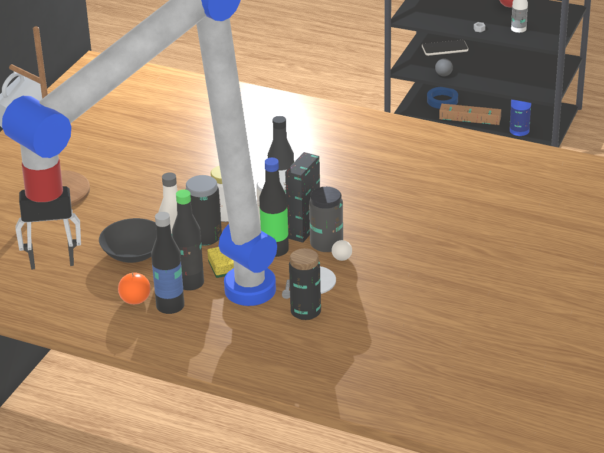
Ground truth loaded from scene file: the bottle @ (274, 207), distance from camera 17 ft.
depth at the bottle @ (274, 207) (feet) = 17
